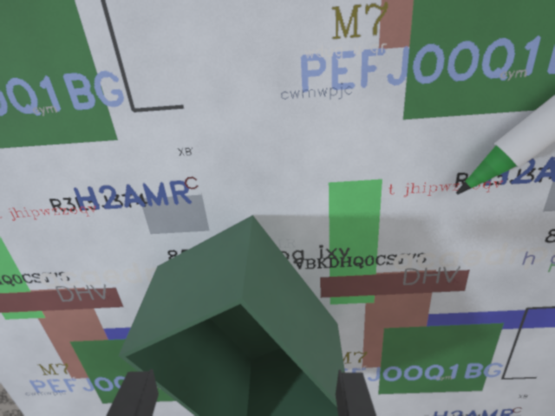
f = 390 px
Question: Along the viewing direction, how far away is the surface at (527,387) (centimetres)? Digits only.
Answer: 28.6

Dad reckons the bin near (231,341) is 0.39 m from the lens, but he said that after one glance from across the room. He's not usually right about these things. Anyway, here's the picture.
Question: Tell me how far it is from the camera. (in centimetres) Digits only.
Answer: 25.8

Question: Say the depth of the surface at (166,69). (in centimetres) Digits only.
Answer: 17.2

